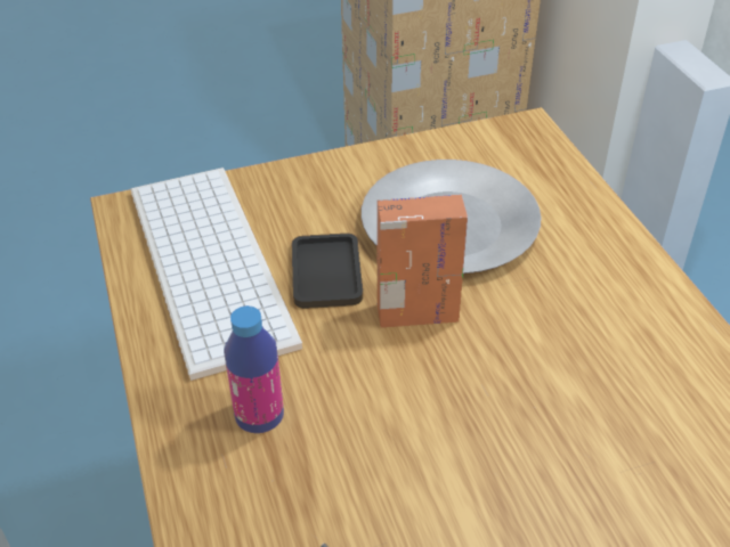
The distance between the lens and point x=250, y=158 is 2881 millimeters.
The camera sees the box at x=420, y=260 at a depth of 1017 millimeters.
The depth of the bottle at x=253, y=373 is 910 millimeters.
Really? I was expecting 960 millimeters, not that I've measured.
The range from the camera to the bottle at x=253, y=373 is 910 millimeters.
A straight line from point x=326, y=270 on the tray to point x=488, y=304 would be 205 millimeters long.
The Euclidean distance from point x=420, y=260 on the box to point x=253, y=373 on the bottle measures 230 millimeters.
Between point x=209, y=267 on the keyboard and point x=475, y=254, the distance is 332 millimeters.
